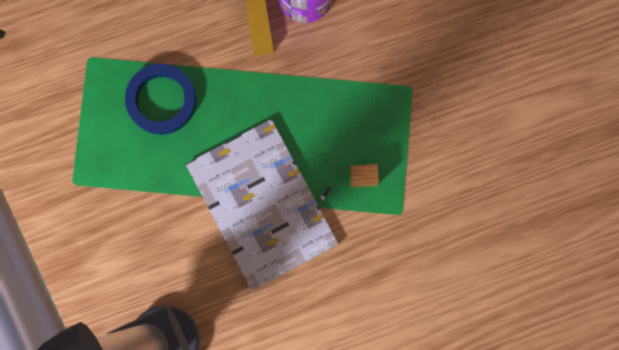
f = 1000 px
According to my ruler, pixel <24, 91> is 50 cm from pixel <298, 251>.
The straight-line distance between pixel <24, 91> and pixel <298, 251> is 50 cm.
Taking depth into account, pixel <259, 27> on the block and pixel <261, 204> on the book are 28 cm apart.
